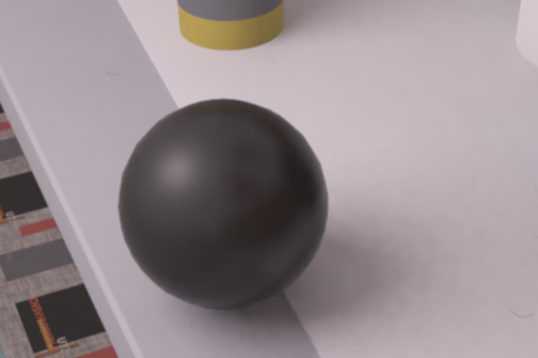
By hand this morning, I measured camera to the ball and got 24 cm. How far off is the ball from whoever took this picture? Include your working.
Distance from the camera = 24.0 cm (as stated)
Answer: 24.0 cm
